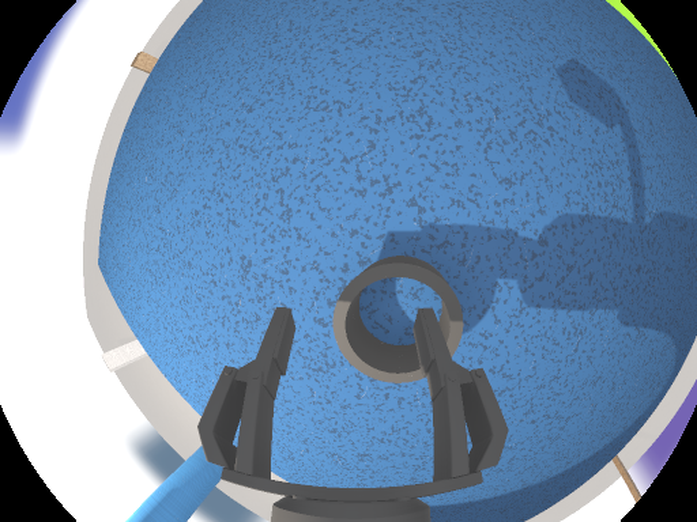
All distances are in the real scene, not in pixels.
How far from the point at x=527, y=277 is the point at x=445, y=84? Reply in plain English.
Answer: Roughly 20 cm in a straight line.
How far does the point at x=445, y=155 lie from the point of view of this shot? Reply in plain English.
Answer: It's 18 cm away.
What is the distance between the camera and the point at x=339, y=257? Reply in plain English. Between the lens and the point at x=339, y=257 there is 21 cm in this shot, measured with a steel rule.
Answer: It's 21 cm, as stated.
